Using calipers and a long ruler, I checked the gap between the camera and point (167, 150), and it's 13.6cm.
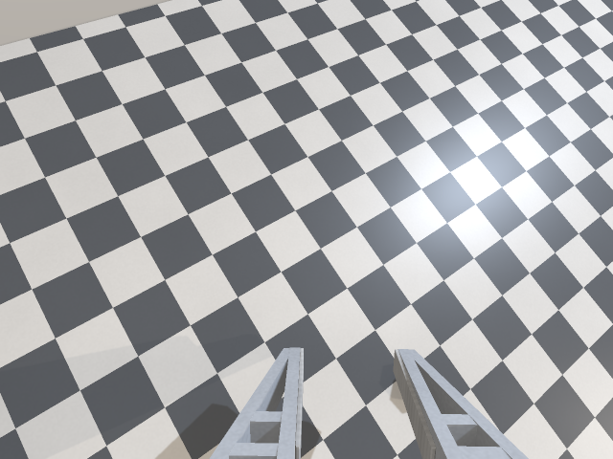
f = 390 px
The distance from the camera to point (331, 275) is 13.1cm.
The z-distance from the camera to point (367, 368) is 12.3cm.
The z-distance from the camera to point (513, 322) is 13.9cm.
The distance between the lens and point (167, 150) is 13.6cm.
